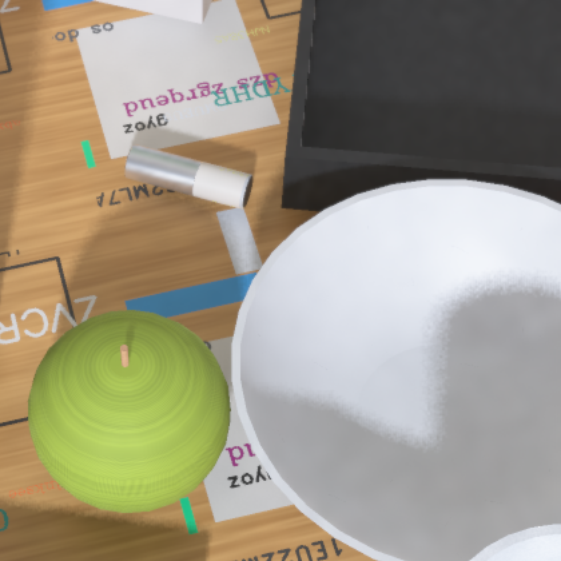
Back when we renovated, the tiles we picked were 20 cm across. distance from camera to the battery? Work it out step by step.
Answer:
Physical span ~ 1.3 cm
Edges: (184, 192), (192, 160)
Span in pixels = sqrt((192 - 184)**2 + (192 - 160)**2) = 33 px
Focal length ~ 1550 px
Distance = focal length * physical span / span in pixels = 1550 * 1.3 / 33 = 61.1 cm
